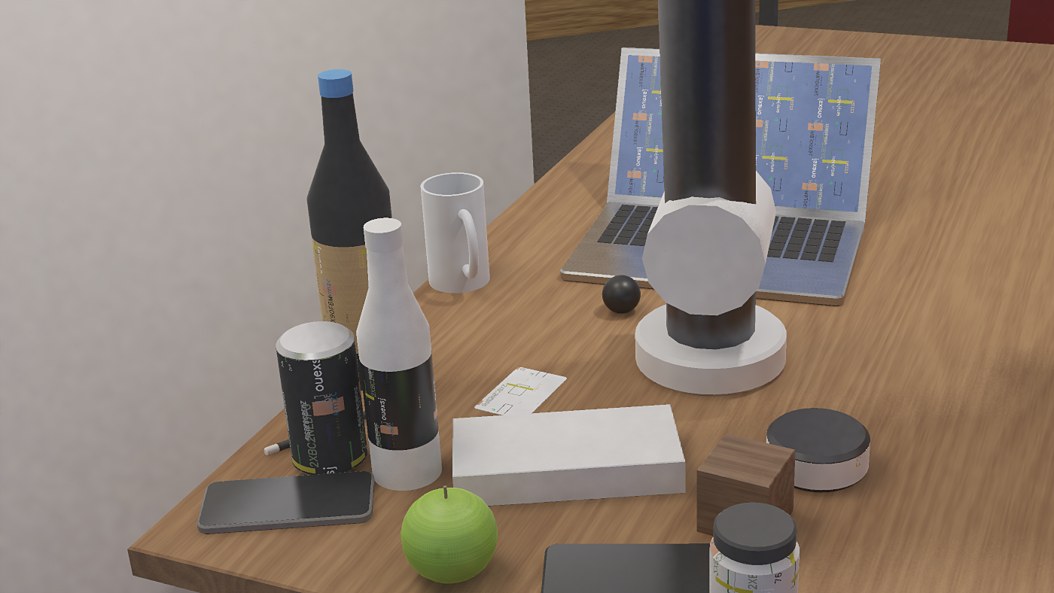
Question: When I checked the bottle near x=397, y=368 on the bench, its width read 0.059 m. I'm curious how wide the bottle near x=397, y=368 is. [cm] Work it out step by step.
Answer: True size: about 5.9 cm (from the question)
So the width is 5.9 cm.
